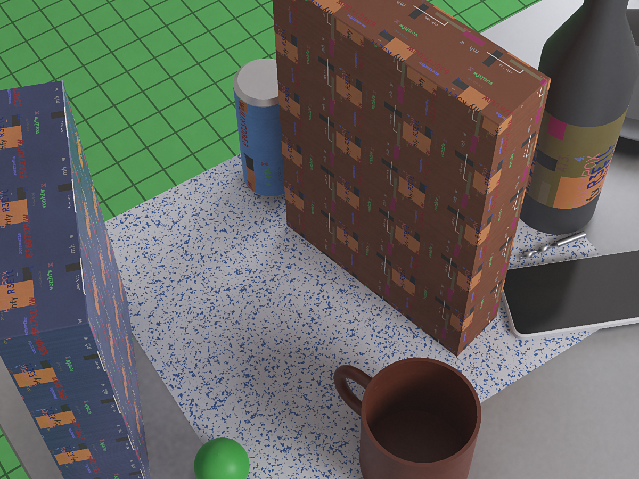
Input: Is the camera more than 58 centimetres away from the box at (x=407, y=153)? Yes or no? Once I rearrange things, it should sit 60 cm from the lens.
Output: yes
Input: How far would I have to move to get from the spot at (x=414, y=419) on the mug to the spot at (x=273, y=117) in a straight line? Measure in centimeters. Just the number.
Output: 27.3
